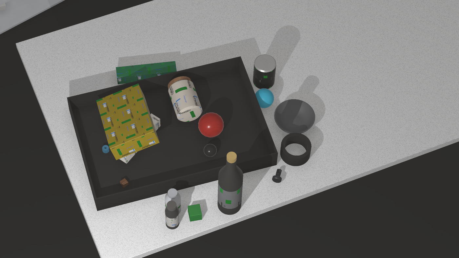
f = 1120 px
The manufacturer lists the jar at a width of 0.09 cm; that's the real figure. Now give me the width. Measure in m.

Roughly 0.09 m. The 0.09 cm figure must have the wrong number or unit.

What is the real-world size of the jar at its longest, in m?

It comes to about 0.15 m.

